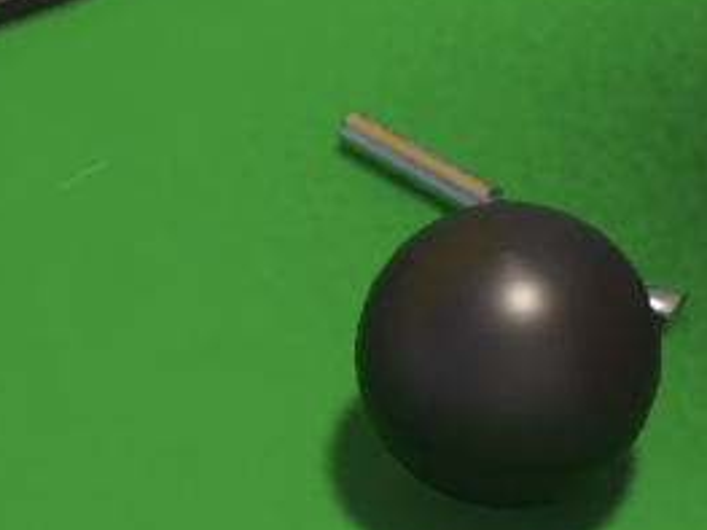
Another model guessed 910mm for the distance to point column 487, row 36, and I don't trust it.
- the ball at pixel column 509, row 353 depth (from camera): 884mm
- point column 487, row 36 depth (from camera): 1015mm
